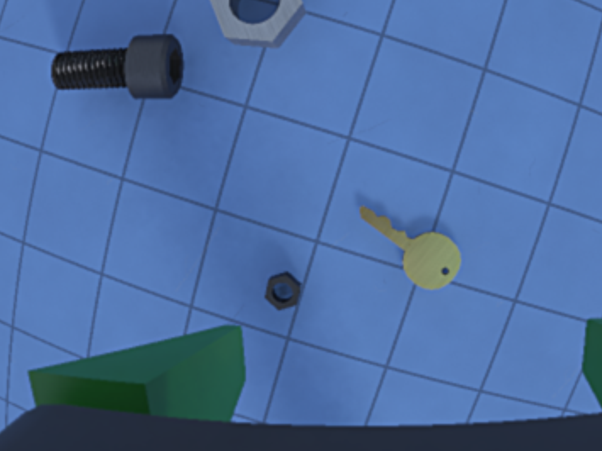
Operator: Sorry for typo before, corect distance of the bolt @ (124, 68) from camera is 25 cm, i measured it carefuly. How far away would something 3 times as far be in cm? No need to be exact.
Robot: 75 cm
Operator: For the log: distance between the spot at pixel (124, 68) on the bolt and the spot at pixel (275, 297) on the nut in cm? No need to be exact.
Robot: Around 13 cm
